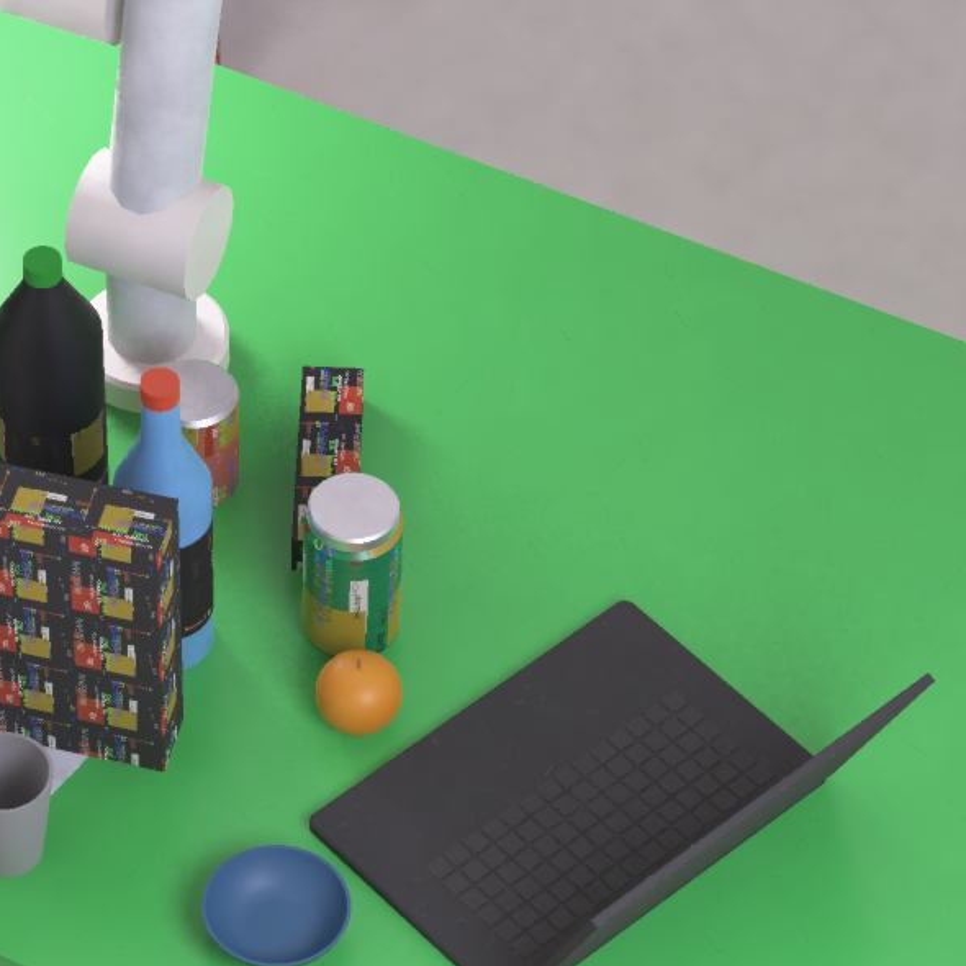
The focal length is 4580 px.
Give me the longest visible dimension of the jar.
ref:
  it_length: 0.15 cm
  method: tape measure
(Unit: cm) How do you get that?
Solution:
0.15 cm can't be right, so I'll go by the picture.
Depth ≈ 358.2 cm
Endpoints: (352, 473), (352, 649)
Size in the image = 649 − 473 = 176 px
Real size = depth × size in the image ÷ focal length = 358.2 × 176 ÷ 4580 = 13.8 cm
